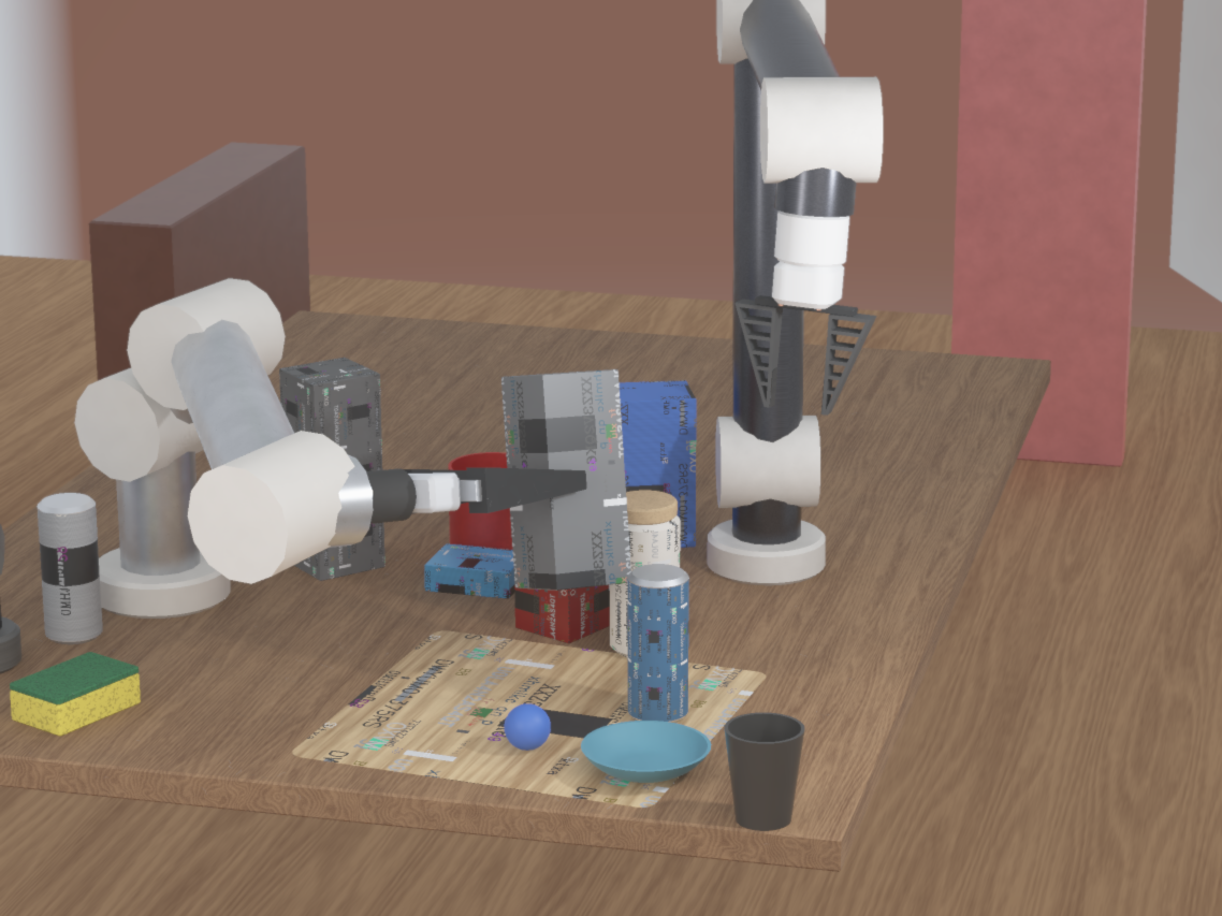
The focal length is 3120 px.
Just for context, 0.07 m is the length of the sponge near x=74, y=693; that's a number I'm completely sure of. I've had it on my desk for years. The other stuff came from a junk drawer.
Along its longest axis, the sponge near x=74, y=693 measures 0.07 m.
